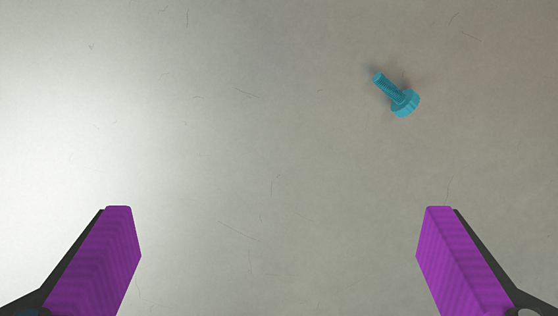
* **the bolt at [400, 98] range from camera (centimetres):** 19.3
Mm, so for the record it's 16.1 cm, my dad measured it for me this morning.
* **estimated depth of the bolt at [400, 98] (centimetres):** 16.1
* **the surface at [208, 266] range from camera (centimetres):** 21.1
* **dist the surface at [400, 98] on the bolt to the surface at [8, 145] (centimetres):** 16.8
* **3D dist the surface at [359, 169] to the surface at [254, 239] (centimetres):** 6.5
